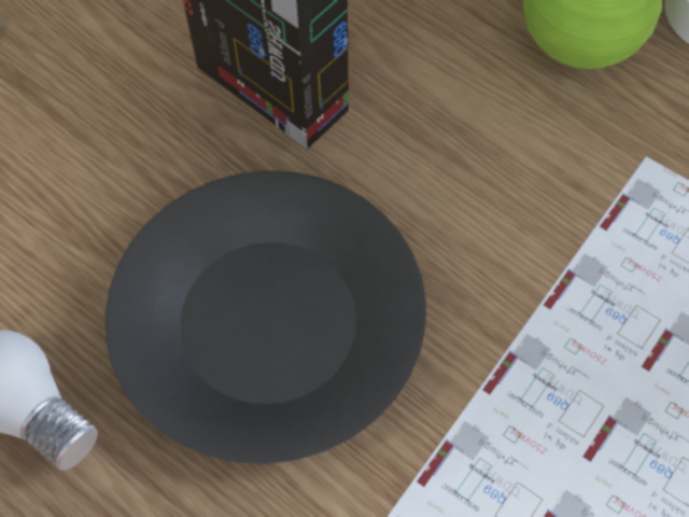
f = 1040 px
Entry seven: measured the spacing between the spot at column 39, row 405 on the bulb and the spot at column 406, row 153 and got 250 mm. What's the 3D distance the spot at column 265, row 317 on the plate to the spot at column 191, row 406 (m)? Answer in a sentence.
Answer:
The direct distance between the spot at column 265, row 317 on the plate and the spot at column 191, row 406 works out to 0.064 metres.
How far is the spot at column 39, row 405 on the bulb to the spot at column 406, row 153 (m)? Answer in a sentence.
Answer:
The Euclidean distance from the spot at column 39, row 405 on the bulb to the spot at column 406, row 153 measures 0.25 metres.
